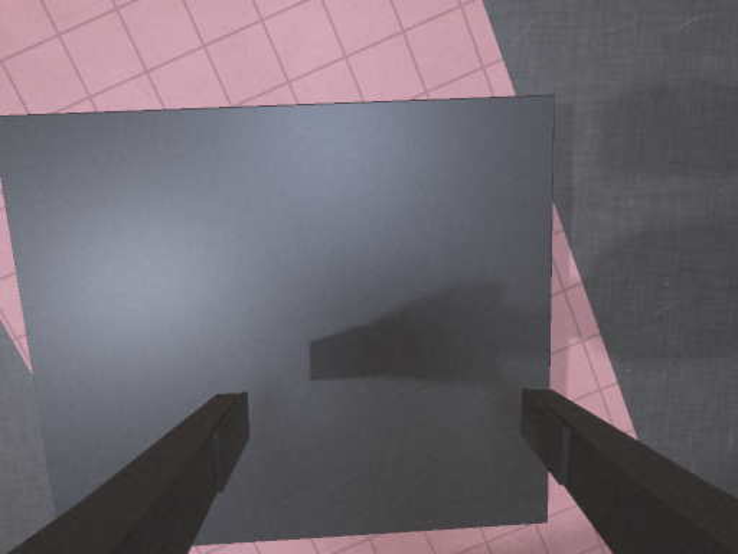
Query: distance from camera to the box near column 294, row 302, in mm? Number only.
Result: 180
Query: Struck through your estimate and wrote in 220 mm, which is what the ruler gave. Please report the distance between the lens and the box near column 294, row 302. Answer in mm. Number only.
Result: 220
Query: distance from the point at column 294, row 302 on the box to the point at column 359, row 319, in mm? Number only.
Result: 37
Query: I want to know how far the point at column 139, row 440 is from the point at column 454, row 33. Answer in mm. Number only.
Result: 315
